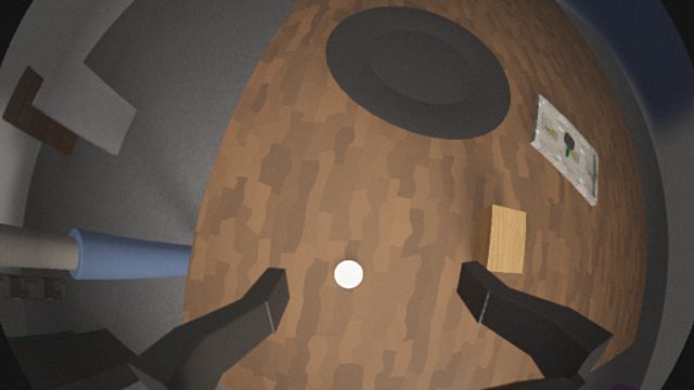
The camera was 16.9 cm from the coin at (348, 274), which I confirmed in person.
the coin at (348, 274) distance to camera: 16.9 cm
